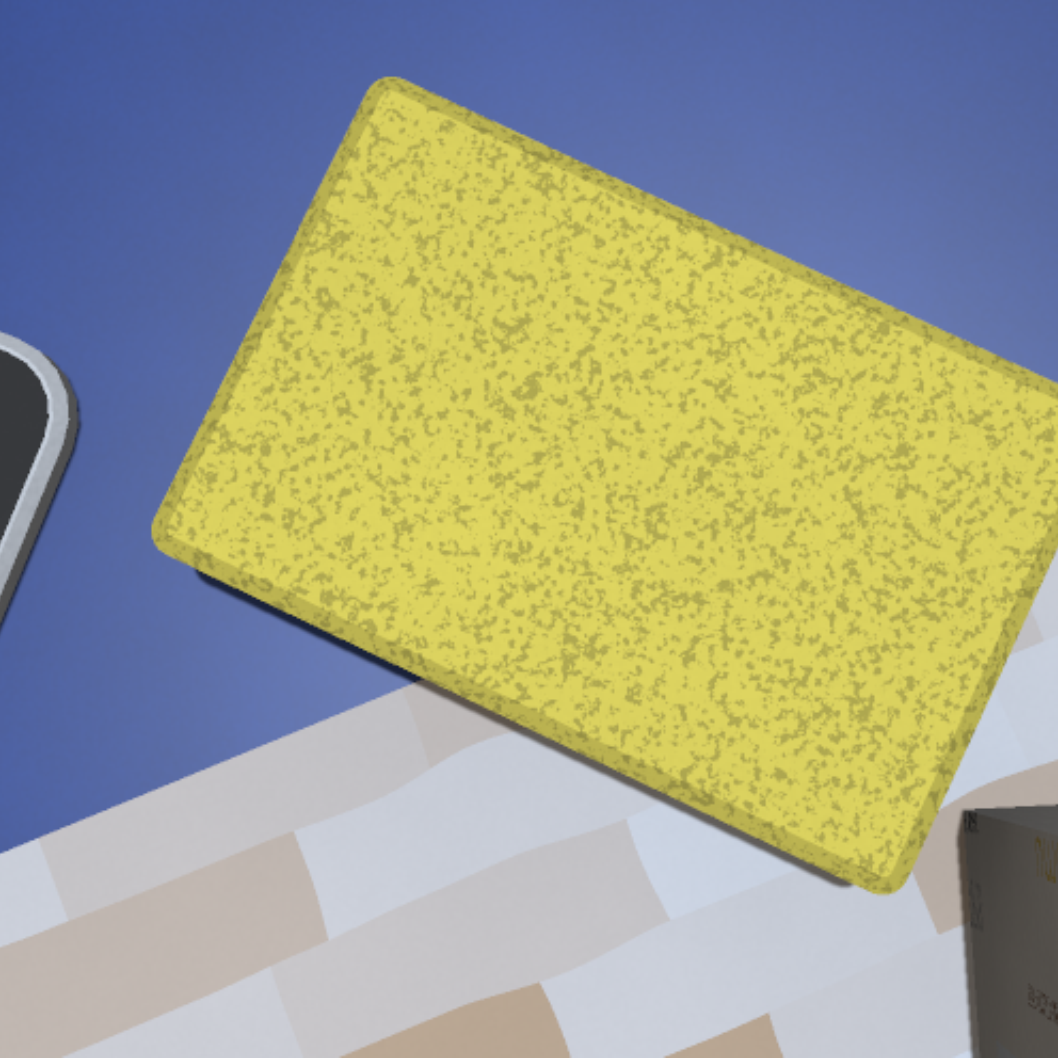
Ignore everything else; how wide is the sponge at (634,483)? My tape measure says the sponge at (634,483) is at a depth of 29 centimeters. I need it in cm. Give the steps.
Distance = 29.0 cm (given)
Opposite edges: (520, 721), (750, 241)
Size in pixels = sqrt((750 - 520)^2 + (721 - 241)^2) = 532 px
Focal length ≈ 2470 px
Real size = distance * size in pixels / focal length = 29.0 * 532 / 2470 = 6.2 cm
